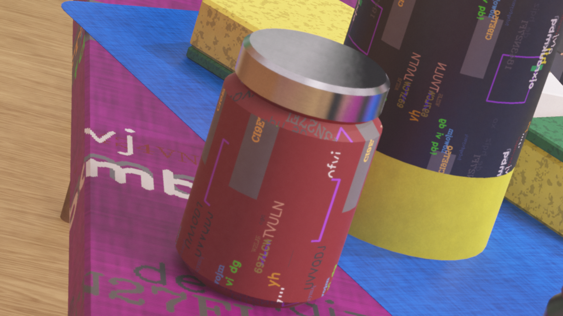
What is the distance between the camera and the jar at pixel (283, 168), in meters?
0.785

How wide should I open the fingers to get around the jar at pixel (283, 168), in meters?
0.063

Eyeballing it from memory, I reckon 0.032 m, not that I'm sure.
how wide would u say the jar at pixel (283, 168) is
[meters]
0.063

